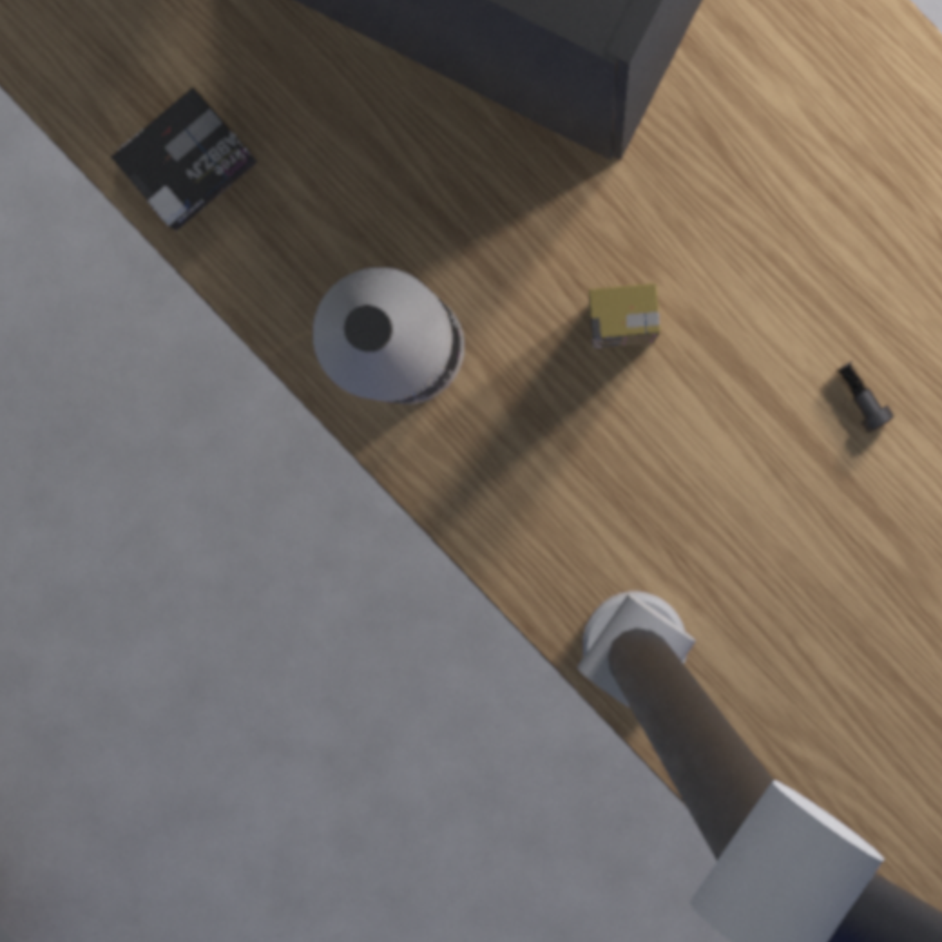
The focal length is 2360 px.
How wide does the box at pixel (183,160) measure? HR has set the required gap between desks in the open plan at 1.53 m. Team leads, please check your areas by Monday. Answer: ~0.08 m
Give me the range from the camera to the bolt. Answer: ~1.78 m
